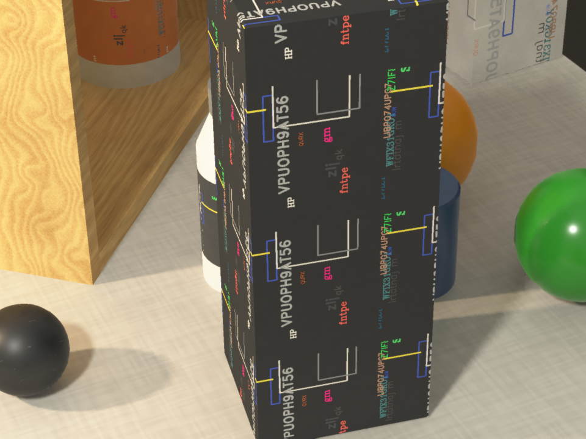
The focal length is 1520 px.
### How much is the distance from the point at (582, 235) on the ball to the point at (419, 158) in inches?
5.2 inches.

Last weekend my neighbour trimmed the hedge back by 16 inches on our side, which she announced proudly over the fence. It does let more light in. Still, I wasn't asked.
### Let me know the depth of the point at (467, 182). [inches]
31.3 inches.

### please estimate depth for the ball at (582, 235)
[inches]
26.4 inches.

